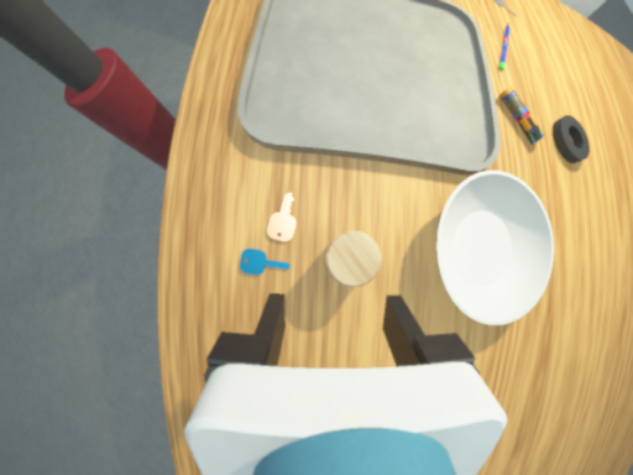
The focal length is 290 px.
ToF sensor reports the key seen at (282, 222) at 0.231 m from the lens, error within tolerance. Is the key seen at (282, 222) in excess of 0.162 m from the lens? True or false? True.
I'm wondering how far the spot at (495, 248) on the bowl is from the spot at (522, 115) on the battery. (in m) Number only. 0.144
